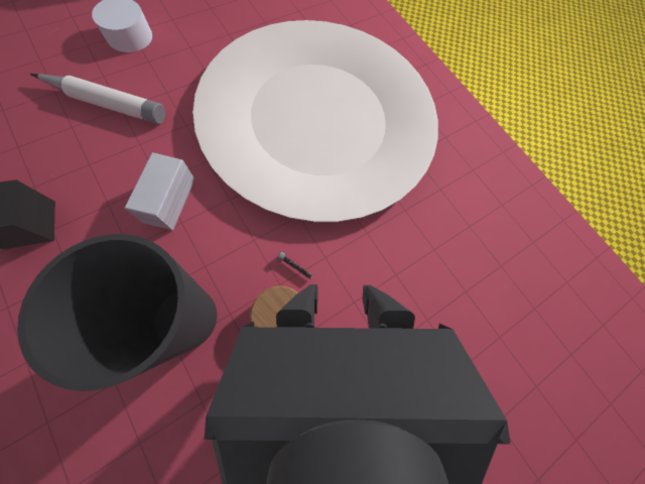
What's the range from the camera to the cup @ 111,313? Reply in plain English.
The distance from the camera to the cup @ 111,313 is 0.171 m.
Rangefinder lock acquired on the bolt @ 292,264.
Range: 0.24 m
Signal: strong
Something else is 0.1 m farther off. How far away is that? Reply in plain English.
That would be 0.34 m.
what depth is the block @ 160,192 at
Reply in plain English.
The block @ 160,192 sits 0.222 m from the camera.
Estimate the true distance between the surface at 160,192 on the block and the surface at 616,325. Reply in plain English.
Between the surface at 160,192 on the block and the surface at 616,325, the distance is 0.409 m.
